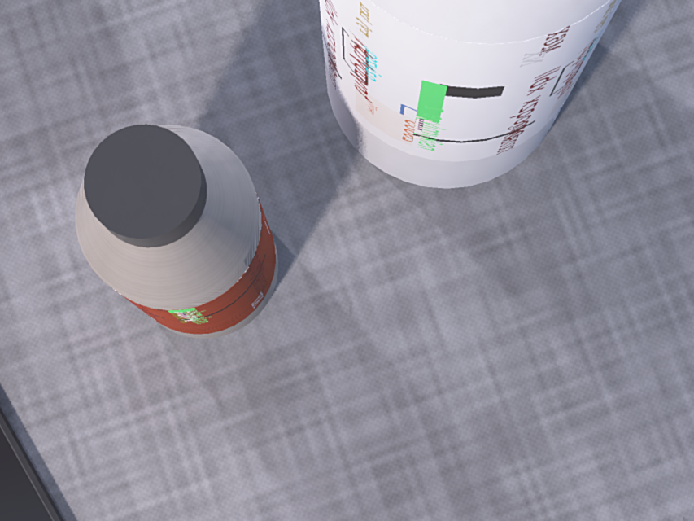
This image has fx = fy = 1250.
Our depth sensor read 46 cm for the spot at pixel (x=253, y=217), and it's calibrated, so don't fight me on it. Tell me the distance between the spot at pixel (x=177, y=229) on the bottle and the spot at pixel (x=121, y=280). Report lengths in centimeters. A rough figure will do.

About 5 cm

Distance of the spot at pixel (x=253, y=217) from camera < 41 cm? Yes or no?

No

